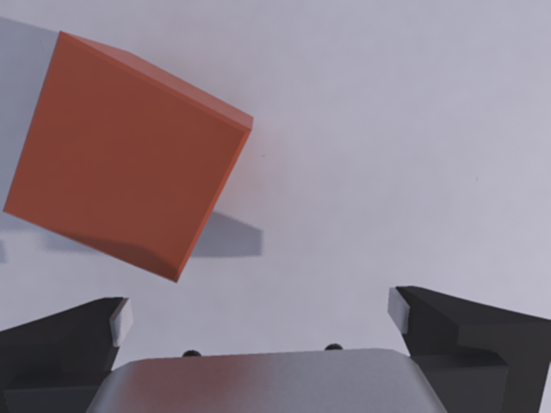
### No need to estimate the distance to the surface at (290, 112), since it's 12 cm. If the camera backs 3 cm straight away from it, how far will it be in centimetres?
15 cm

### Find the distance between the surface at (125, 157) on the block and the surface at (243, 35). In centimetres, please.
5.9 cm

